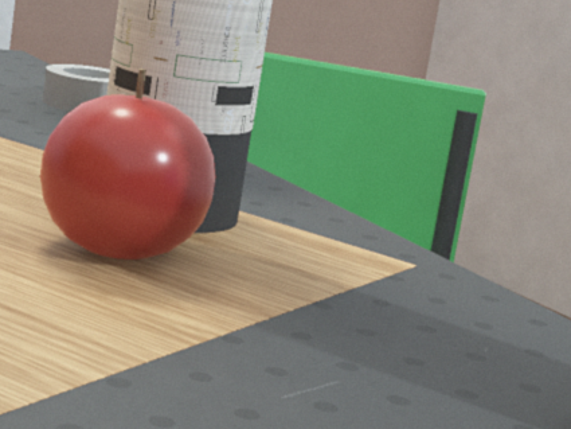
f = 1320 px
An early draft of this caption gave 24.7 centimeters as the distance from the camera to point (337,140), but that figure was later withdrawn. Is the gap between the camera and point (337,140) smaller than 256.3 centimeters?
Yes.
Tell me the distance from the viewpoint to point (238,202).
53.3 centimeters.
